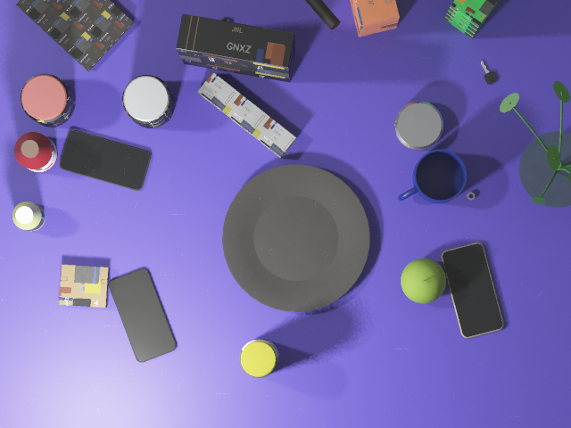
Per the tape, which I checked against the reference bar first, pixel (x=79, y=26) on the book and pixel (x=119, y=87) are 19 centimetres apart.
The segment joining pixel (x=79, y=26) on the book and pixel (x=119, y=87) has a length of 19 centimetres.
